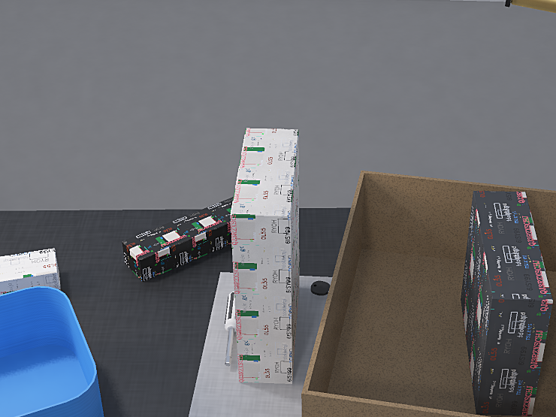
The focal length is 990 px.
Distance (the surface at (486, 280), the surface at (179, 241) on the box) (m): 0.418
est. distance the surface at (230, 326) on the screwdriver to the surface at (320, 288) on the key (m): 0.133
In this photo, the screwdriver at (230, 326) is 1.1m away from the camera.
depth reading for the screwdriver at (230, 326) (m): 1.1
